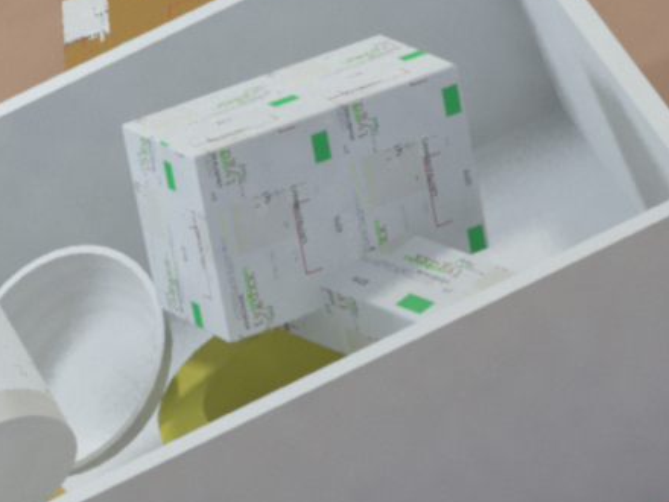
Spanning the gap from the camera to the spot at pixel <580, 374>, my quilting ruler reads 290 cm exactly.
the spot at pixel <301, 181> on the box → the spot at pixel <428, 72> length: 9 cm.
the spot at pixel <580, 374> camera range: 290 cm.
